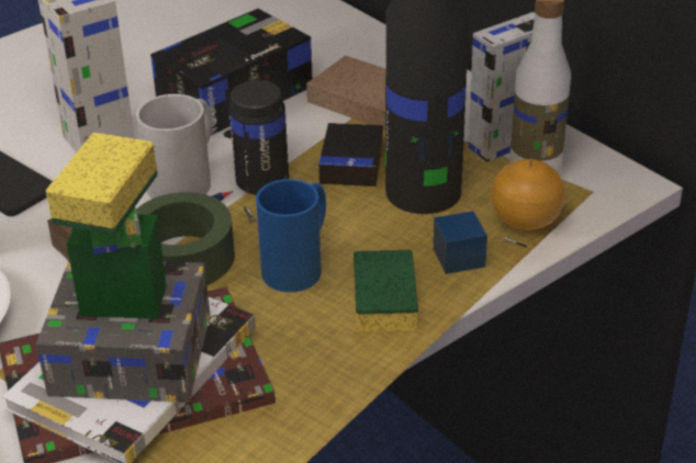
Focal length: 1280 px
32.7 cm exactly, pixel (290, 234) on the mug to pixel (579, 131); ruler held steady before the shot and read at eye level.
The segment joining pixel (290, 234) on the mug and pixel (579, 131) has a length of 32.7 cm.
